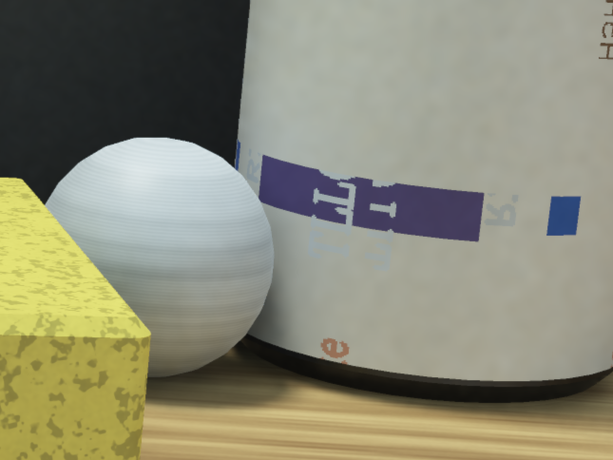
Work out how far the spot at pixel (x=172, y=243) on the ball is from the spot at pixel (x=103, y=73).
approx. 7.8 cm
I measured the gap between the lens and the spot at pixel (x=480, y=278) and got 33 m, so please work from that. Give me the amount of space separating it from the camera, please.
It looks closer to 32.8 cm, so I'd double-check that 33 m.
